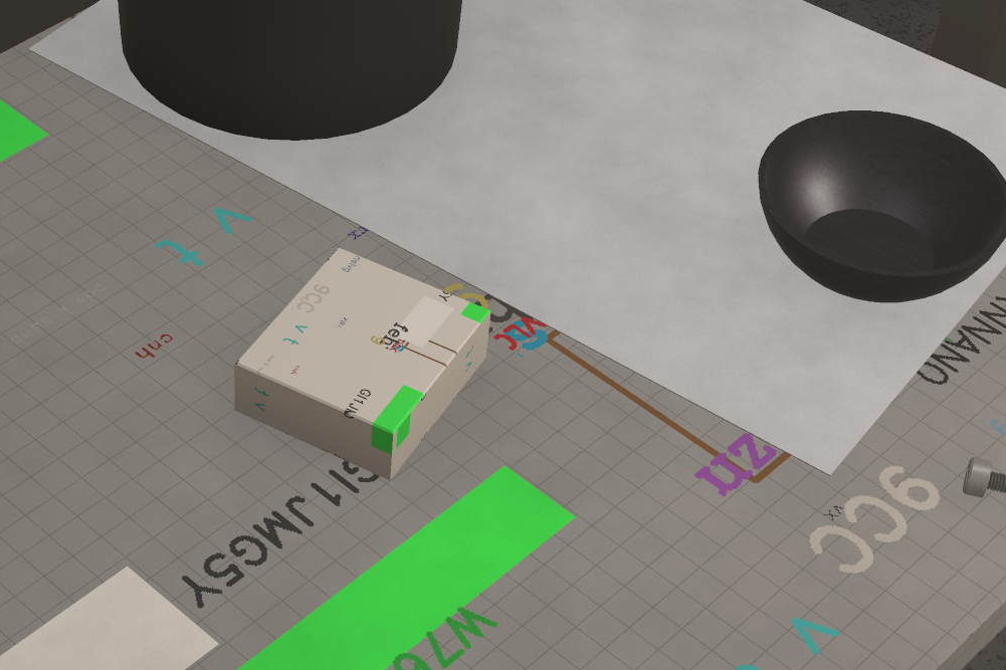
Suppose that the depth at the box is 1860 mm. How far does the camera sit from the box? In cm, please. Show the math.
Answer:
Depth ≈ 186.0 cm (your figure)
Answer: 186.0 cm
